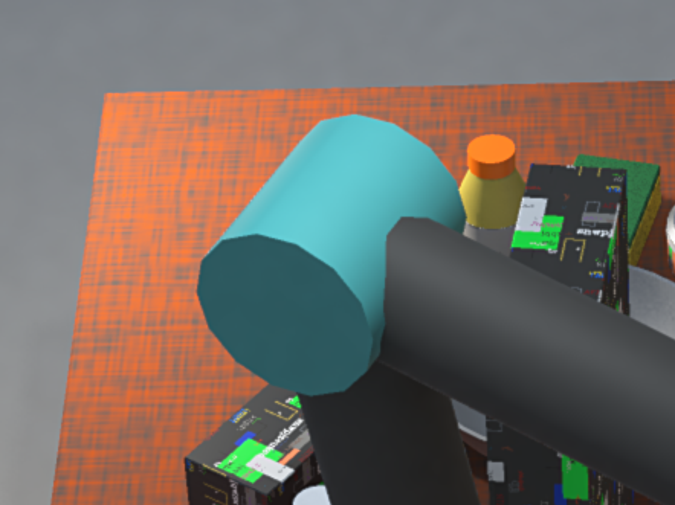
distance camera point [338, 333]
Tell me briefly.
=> Close to 2.18 meters.
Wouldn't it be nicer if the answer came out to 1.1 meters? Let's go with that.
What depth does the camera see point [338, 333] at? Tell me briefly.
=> 2.18 meters or so.
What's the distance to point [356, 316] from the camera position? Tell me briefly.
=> About 2.16 meters from the camera.
